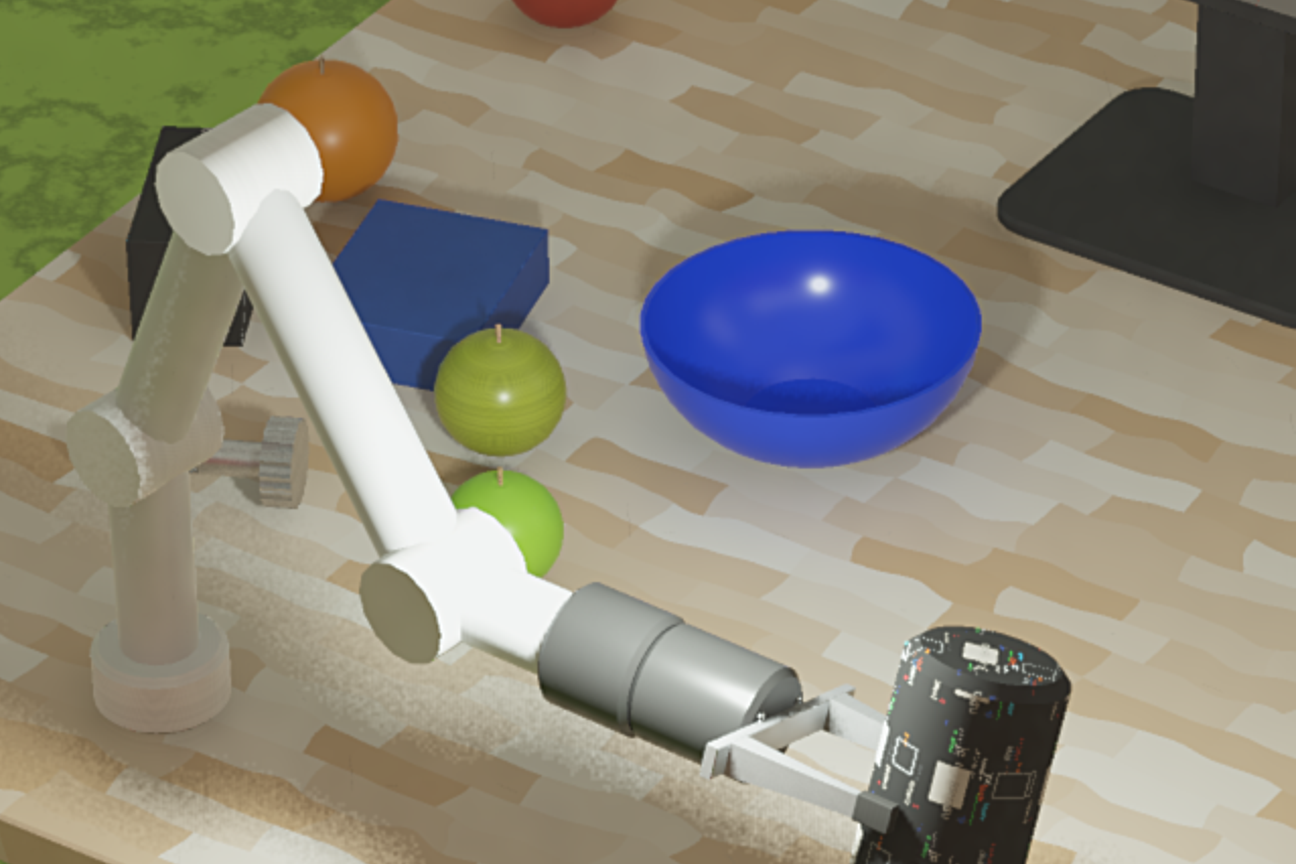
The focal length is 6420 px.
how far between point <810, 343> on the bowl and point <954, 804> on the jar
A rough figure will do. I get 2 feet.
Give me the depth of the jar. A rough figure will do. Roughly 9 feet.
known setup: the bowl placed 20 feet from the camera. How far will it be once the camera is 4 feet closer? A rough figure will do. That comes to 16 feet.
